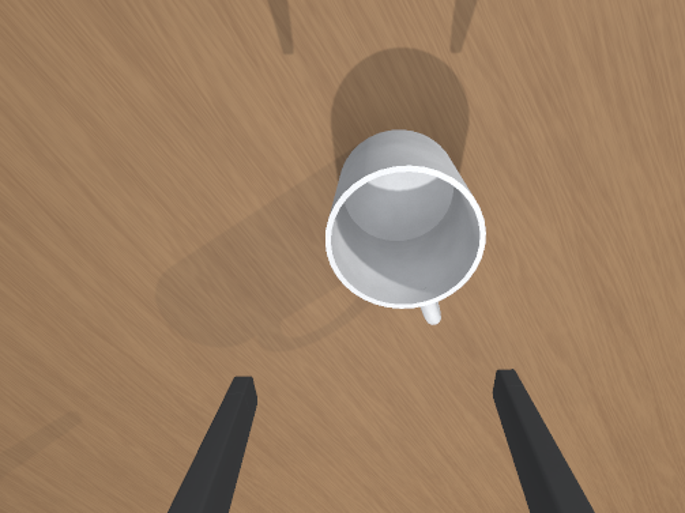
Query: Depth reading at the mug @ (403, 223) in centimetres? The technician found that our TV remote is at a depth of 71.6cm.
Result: about 28.8 centimetres
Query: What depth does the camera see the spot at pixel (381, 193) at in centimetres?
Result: about 27.8 centimetres
